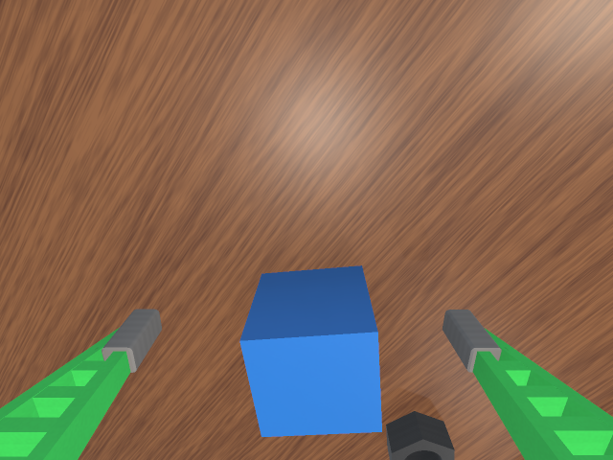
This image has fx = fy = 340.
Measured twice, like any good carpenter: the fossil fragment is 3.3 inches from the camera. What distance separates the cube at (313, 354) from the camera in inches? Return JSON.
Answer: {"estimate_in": 3.7}
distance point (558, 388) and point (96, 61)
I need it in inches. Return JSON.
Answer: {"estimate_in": 6}
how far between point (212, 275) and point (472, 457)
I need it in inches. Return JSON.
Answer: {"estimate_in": 5.9}
